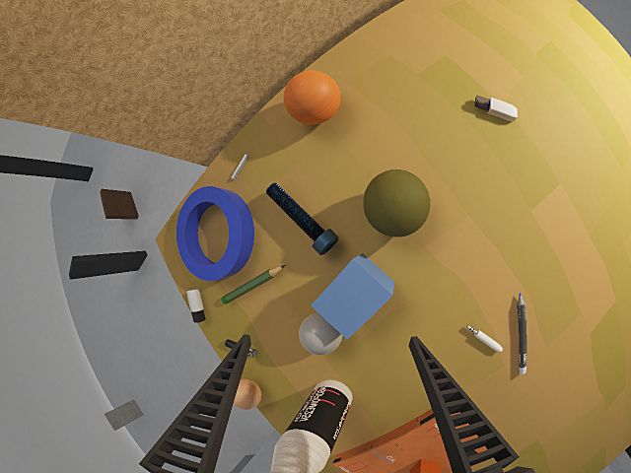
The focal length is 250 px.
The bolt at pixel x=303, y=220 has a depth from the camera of 23.7 cm.
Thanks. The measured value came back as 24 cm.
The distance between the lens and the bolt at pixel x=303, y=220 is 24 cm.
